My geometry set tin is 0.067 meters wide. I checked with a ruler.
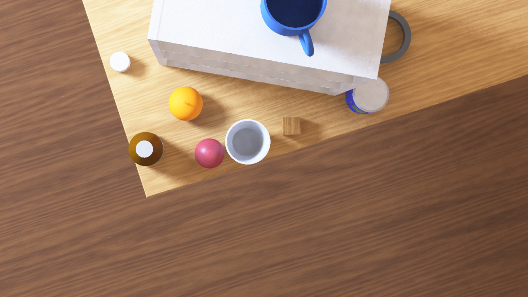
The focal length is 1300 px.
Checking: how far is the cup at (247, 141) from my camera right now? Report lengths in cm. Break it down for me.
Real size ≈ 8.3 cm
Endpoints: (225, 141), (269, 141)
Apparent size = 269 − 225 = 44 px
Depth = focal length × real size / apparent size = 1300 × 8.3 / 44 = 245.2 cm
